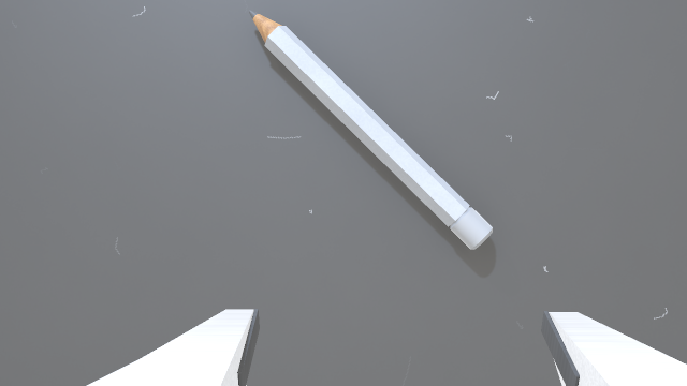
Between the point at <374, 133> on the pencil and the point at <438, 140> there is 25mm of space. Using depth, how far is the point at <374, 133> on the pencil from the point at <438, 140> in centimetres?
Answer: 2.5 cm
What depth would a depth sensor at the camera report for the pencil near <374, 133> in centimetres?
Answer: 21.2 cm
